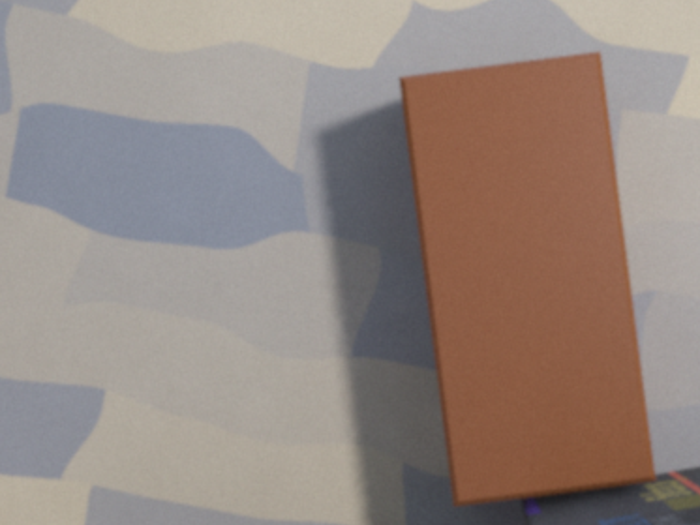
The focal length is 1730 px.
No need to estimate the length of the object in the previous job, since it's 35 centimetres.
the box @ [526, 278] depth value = 26.2 centimetres.
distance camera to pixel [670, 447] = 28.5 centimetres.
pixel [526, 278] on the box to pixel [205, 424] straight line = 6.3 centimetres.
